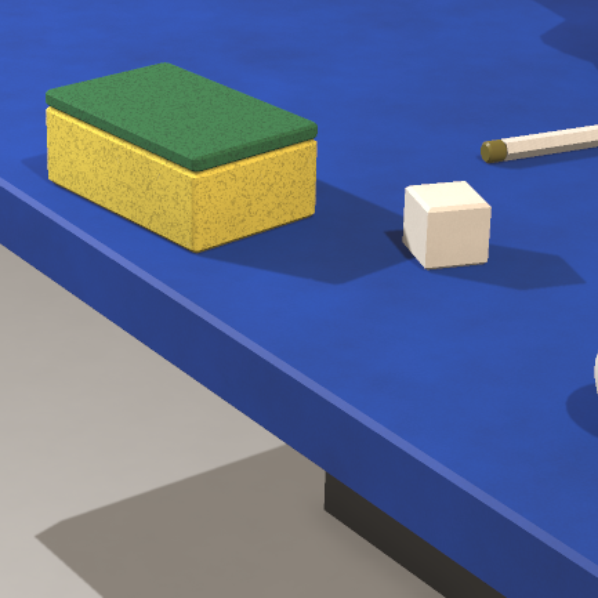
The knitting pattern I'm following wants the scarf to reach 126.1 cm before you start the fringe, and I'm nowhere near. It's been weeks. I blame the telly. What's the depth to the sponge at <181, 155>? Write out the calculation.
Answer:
Physical size ≈ 11.3 cm
Opposite edges: (46, 102), (314, 211)
Apparent size = sqrt((314 - 46)^2 + (211 - 102)^2) = 289 px
Focal length ≈ 1950 px
Distance from the camera = focal length * physical size / apparent size = 1950 * 11.3 / 289 = 76.2 cm
